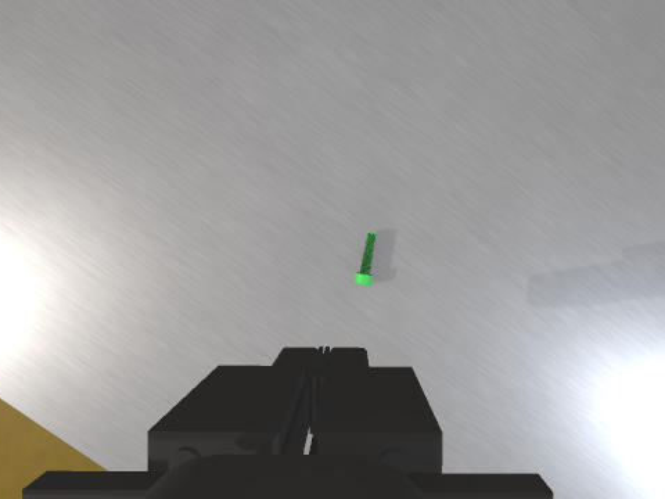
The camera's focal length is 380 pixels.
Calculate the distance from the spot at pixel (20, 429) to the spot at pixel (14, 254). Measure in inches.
53.6in
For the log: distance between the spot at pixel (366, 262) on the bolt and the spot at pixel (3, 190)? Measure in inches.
7.6in
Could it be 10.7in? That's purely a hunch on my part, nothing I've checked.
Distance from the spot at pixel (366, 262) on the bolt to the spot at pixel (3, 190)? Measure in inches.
7.6in
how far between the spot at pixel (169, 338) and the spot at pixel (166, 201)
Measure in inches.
2.9in
